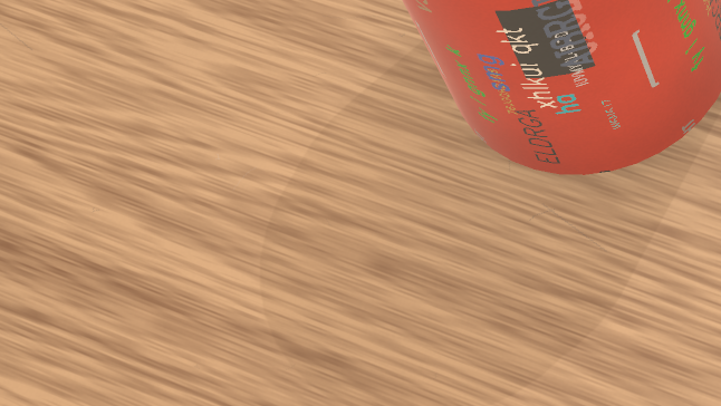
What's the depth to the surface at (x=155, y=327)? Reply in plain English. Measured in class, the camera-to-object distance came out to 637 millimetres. 637 millimetres from the camera.
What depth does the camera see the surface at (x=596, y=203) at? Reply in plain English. 618 millimetres from the camera.
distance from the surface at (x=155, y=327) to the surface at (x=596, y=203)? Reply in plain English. It comes to 111 millimetres.
